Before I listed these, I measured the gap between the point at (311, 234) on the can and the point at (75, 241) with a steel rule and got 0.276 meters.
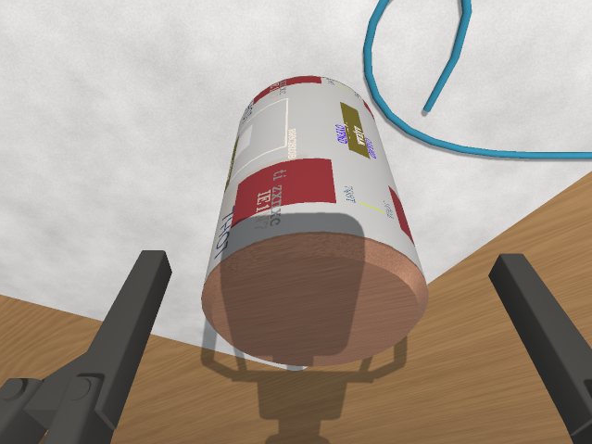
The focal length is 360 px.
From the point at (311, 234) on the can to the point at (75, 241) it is 0.276 meters.
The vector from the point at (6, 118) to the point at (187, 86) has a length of 0.122 meters.
